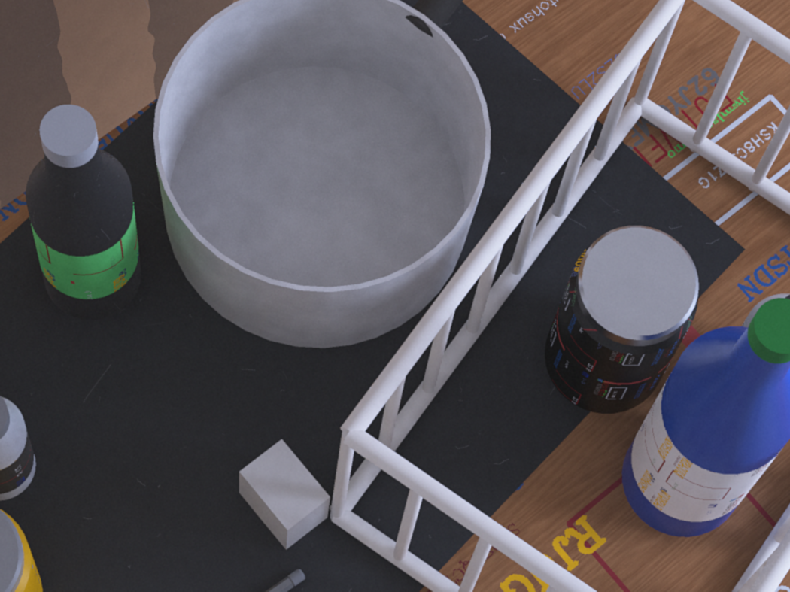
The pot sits 1.56 m from the camera.
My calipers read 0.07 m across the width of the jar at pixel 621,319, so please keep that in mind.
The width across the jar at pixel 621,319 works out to 0.07 m.
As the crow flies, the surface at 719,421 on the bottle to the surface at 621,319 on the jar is 0.1 m.
